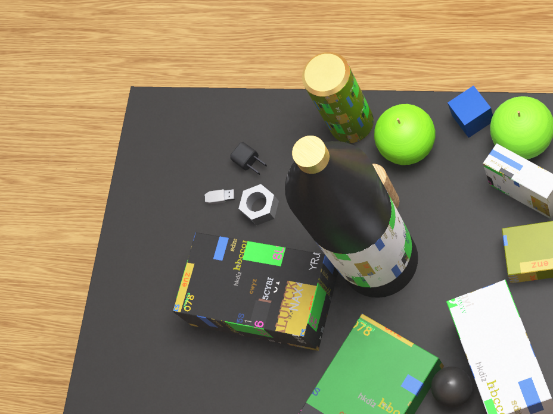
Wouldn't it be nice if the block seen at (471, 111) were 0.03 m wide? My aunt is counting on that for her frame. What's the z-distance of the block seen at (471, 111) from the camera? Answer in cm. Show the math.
True size ≈ 3.9 cm
Endpoints: (456, 121), (485, 101)
Size in pixels = √((485 − 456)² + (121 − 101)²) = 35 px
Focal length ≈ 1170 px
Distance = focal length × true size / size in pixels = 1170 × 3.9 / 35 = 130.4 cm
